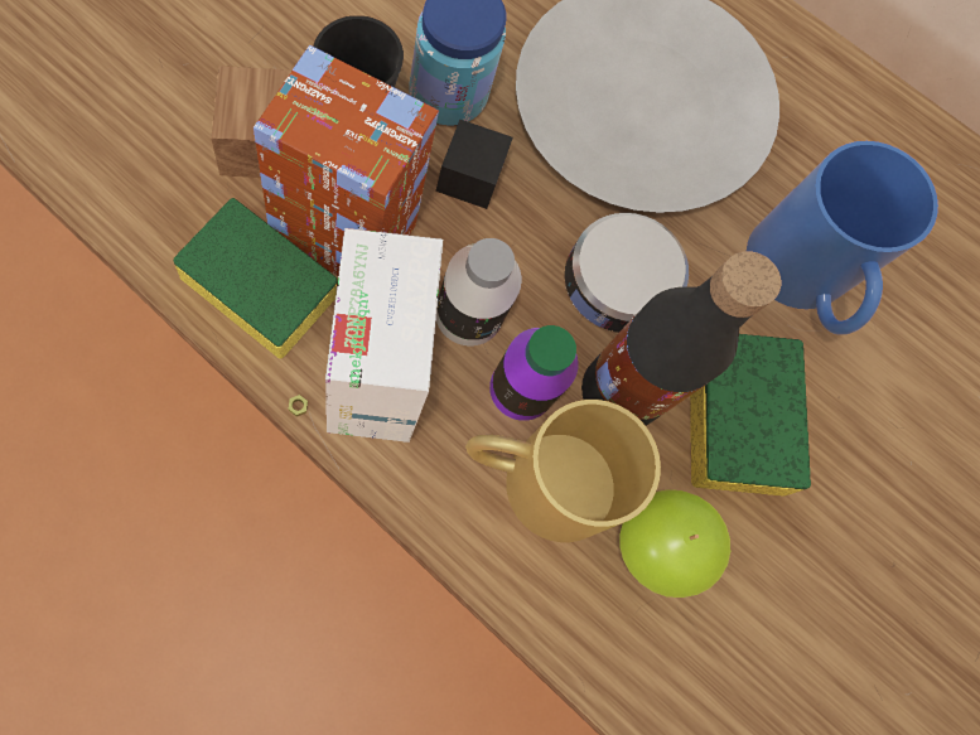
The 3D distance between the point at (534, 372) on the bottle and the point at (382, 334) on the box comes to 5 inches.
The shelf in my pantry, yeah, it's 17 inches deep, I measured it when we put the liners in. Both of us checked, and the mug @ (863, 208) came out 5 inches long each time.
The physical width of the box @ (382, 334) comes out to 2 inches.
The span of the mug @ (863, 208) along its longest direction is 5 inches.
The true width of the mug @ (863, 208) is 3 inches.
